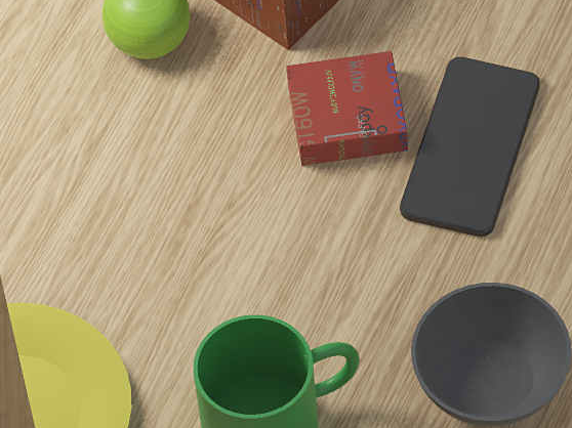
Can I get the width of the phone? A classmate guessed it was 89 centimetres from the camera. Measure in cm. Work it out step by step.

Distance from the camera ≈ 274.4 cm
Edges: (424, 131), (515, 161)
Span in the image = √((515 - 424)² + (161 - 131)²) = 96 px
Focal length ≈ 3620 px
Actual span = distance from the camera · span in the image / focal length = 274.4 · 96 / 3620 = 7.3 cm
